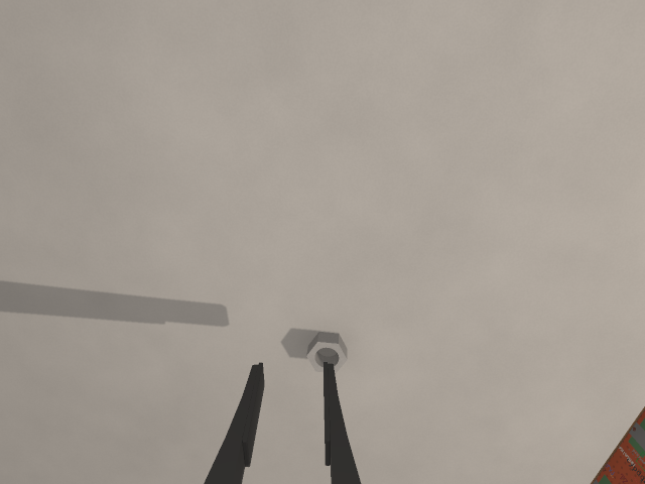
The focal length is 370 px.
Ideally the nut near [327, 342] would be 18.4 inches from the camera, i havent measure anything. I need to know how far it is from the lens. Approx. 6.5 inches.
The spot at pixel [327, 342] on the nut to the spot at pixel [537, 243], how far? Approx. 3.8 inches.
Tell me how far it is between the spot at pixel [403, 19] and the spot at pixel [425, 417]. Approx. 6.9 inches.
